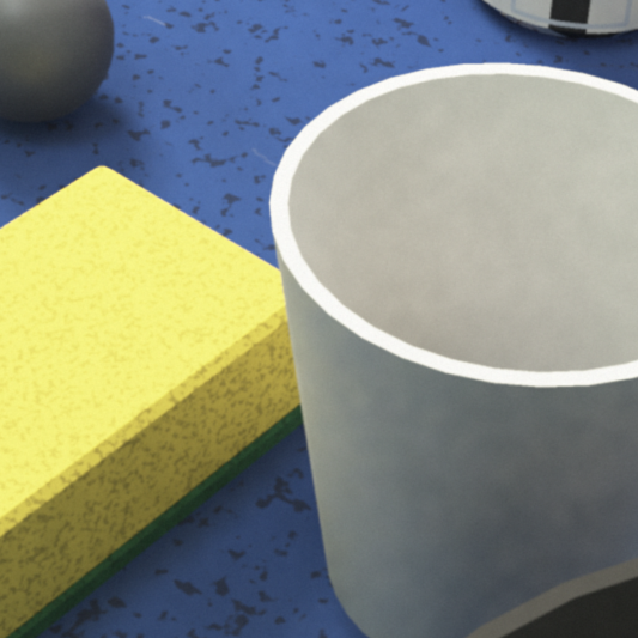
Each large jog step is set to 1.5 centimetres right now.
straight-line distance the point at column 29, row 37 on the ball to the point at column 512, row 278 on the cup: 15 centimetres
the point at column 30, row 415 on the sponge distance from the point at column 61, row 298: 3 centimetres
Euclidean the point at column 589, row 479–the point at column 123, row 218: 13 centimetres
